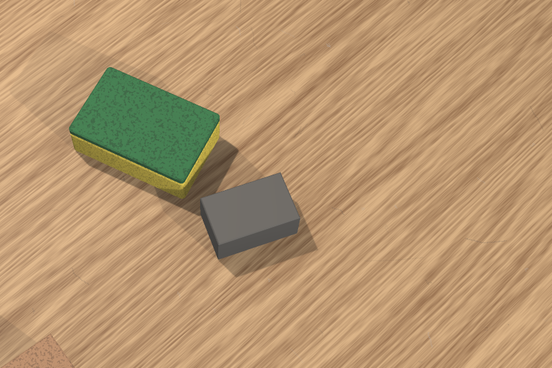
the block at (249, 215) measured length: 2.4 in
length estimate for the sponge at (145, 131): 3.7 in
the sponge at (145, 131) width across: 2.5 in
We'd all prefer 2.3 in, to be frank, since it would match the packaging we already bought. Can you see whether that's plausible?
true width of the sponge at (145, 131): 2.5 in
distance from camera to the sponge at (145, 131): 26.2 in
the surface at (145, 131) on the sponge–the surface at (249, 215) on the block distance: 3.7 in
